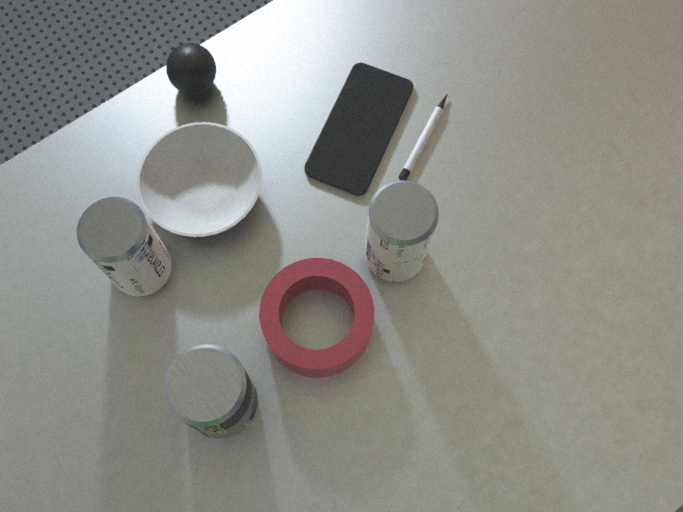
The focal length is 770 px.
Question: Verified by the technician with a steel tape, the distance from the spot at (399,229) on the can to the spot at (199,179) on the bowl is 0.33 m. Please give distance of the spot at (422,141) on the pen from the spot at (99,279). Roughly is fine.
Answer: 0.48 m

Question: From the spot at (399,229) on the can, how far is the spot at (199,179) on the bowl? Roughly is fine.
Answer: 0.33 m

